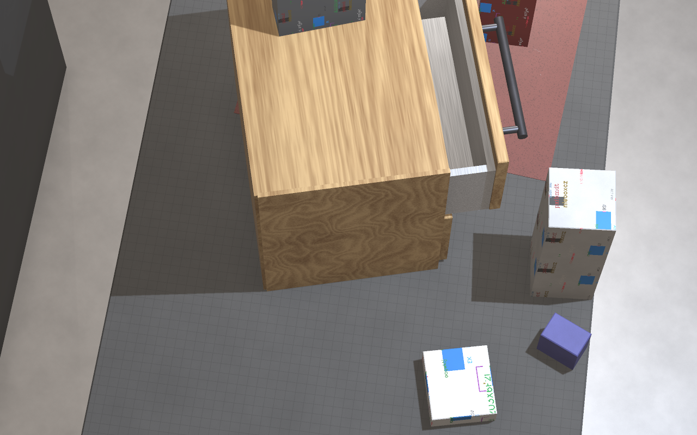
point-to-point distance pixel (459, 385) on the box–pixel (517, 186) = 0.27 metres
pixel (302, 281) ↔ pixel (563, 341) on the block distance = 0.31 metres
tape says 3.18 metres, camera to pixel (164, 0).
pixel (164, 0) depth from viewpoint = 3.18 metres
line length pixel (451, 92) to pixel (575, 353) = 0.34 metres
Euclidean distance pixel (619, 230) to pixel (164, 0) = 0.89 metres
